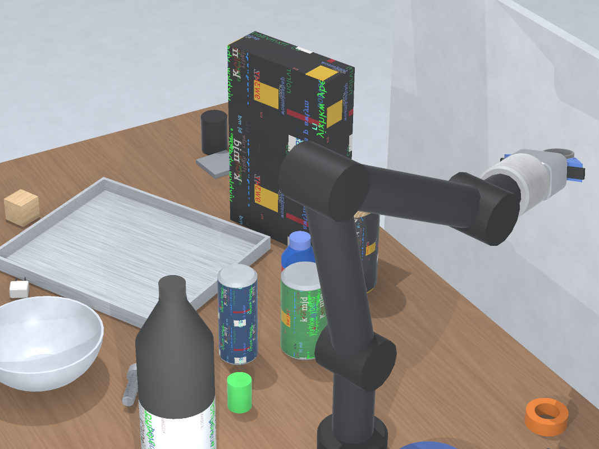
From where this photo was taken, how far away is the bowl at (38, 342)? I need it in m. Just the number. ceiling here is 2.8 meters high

2.05

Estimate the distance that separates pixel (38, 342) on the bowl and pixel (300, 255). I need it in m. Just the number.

0.38

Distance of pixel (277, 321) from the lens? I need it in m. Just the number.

2.11

